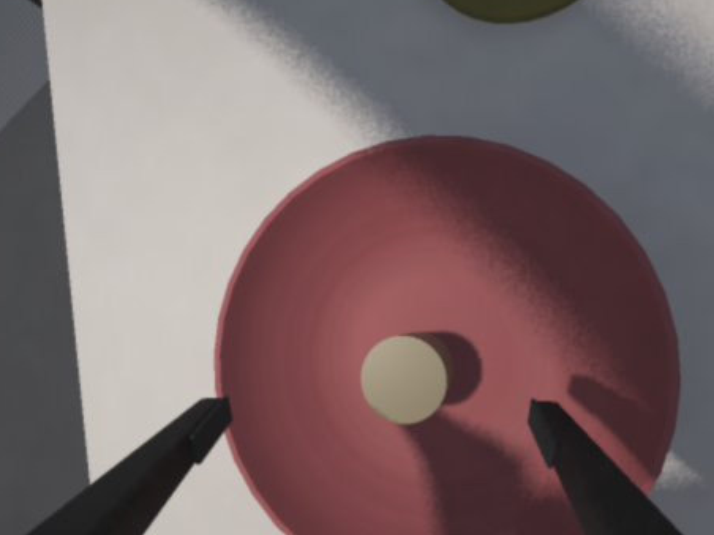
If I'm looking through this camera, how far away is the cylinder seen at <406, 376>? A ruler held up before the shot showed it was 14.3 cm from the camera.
14.3 cm
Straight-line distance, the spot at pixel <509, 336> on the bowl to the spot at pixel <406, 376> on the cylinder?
5.7 cm
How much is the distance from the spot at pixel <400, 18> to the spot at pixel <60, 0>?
22.7 cm
